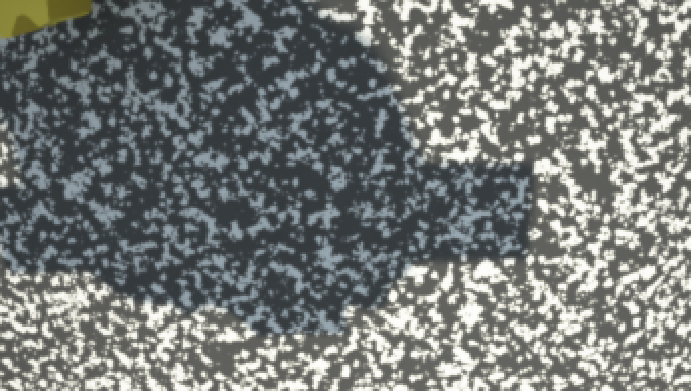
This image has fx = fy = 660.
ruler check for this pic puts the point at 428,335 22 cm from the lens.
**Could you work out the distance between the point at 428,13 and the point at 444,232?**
6.8 cm

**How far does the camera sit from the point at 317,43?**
18.8 cm

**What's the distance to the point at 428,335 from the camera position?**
22 cm

